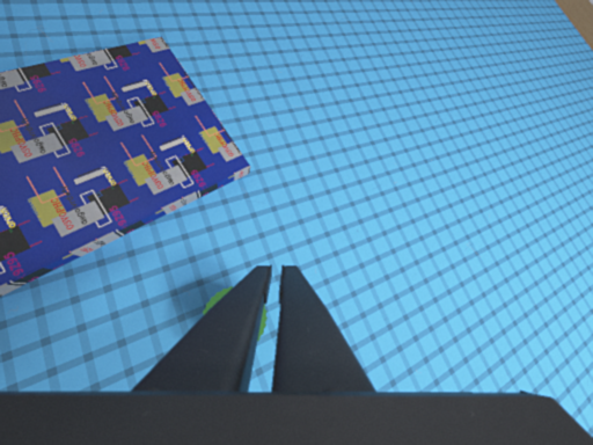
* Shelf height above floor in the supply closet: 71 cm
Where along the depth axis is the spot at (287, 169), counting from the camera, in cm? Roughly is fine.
around 27 cm
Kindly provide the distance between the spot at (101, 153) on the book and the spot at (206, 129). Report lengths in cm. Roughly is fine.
around 9 cm
